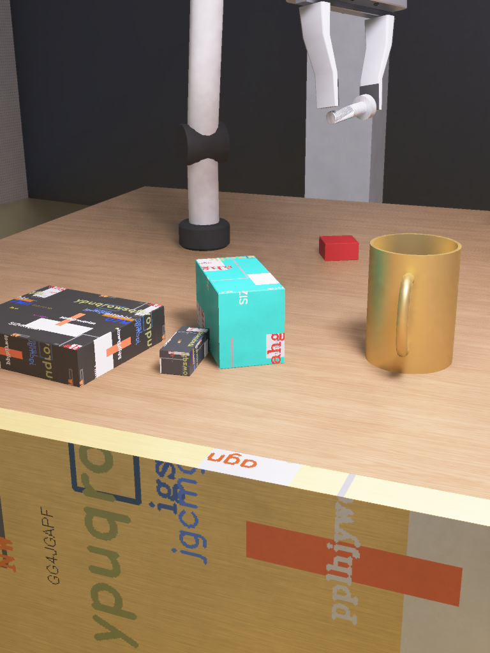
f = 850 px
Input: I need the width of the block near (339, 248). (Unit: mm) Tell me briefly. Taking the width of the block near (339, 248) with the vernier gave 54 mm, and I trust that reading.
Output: 54 mm
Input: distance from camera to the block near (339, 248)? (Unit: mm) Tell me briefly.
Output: That's 1151 mm.
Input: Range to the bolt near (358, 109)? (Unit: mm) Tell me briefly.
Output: The depth is 795 mm.
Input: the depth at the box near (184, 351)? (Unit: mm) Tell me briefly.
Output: 782 mm from the camera.
